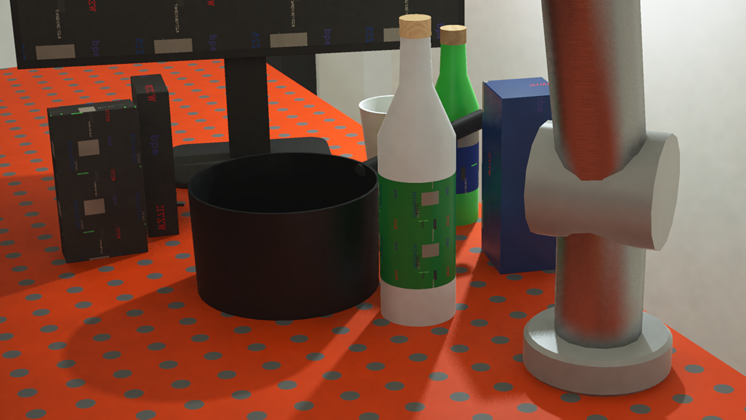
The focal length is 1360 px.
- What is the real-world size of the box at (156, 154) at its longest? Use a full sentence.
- The longest visible dimension of the box at (156, 154) is 0.19 metres.
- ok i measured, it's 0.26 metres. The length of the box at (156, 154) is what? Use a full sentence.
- The true length of the box at (156, 154), not its pixel size, is 0.26 metres.
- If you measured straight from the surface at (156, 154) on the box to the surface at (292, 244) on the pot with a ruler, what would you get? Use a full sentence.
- The 3D distance between the surface at (156, 154) on the box and the surface at (292, 244) on the pot comes to 0.41 metres.
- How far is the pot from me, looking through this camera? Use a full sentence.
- Along the camera's viewing axis, the pot is 1.84 metres out.
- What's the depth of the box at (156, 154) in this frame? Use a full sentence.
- Measured from the camera, the box at (156, 154) is 2.14 metres away.
